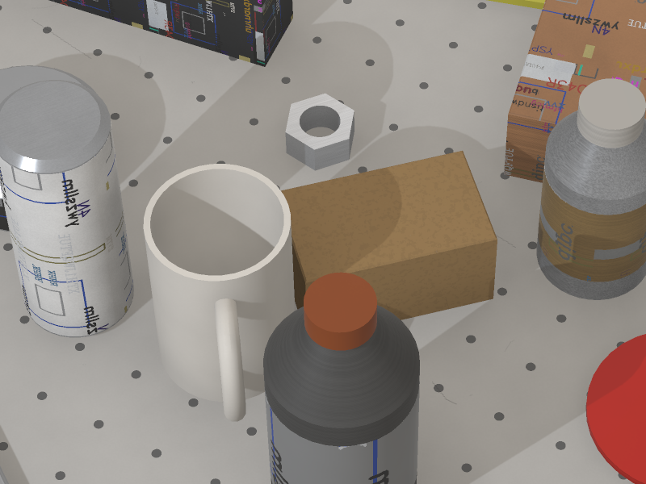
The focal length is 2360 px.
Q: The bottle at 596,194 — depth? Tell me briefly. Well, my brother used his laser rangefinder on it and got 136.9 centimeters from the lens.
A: In camera coordinates, the bottle at 596,194 has a depth of 136.9 centimeters.
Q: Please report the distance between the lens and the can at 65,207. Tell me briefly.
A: The camera is separated from the can at 65,207 by 133.1 centimeters.
